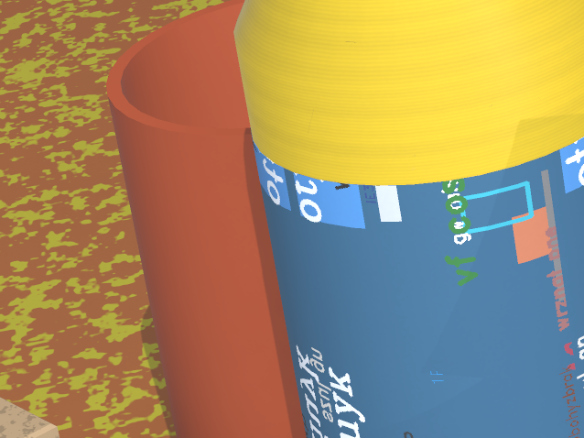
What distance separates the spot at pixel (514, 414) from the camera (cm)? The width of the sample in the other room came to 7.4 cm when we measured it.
roughly 54 cm
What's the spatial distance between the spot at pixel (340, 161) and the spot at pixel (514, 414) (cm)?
roughly 5.6 cm
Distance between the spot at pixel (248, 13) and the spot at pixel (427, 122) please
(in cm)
roughly 4.3 cm
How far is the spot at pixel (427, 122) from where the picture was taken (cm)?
roughly 51.5 cm
